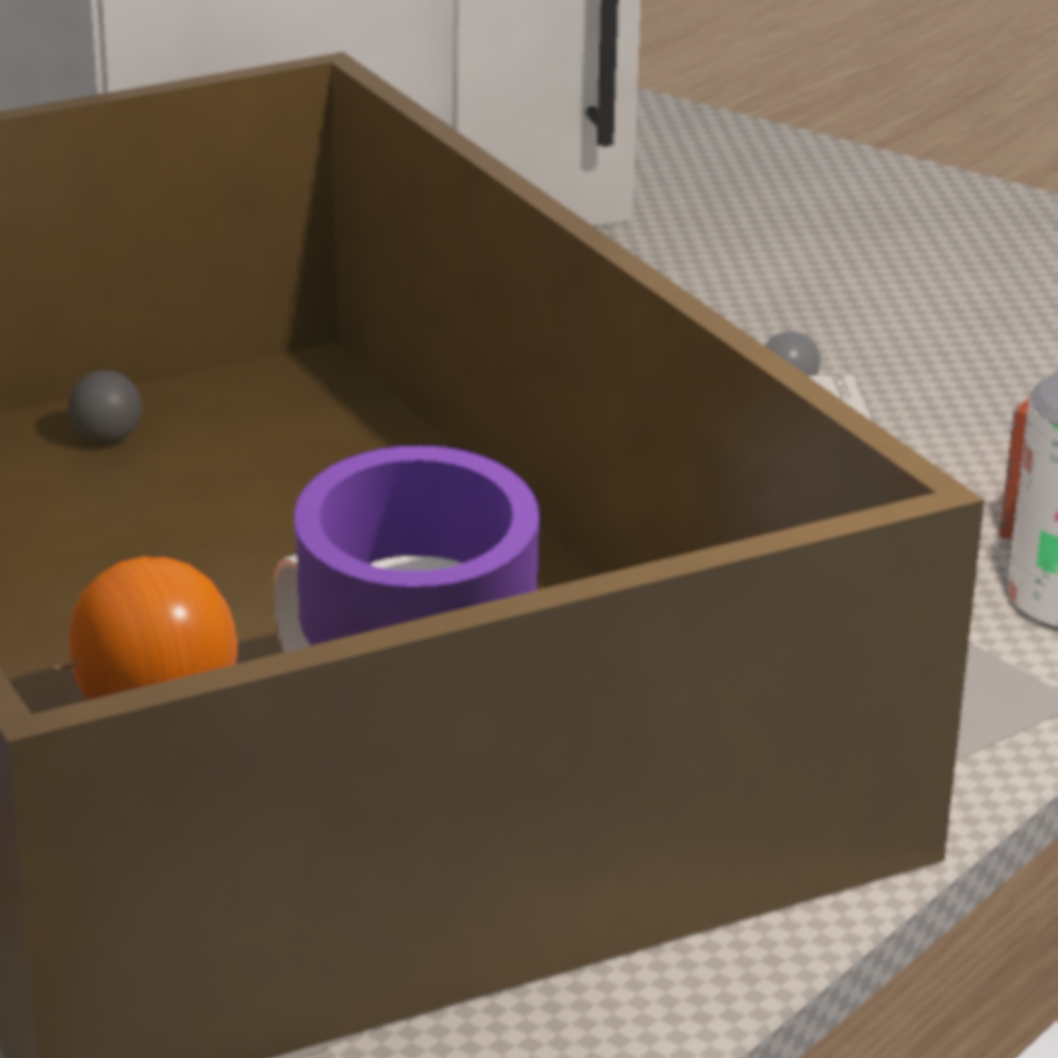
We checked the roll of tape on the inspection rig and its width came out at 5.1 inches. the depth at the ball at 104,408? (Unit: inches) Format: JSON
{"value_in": 80.6}
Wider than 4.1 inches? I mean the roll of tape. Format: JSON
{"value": true}
